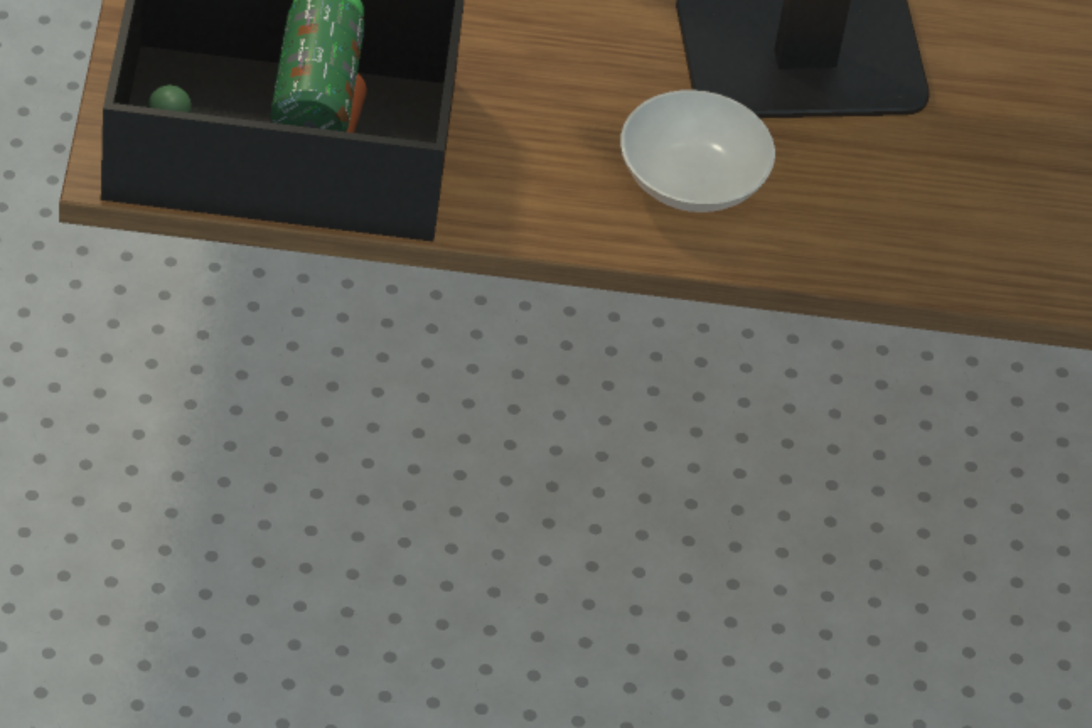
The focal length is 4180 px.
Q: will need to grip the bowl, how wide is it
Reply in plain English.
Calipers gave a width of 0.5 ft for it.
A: In reality, the bowl is 0.5 ft wide.
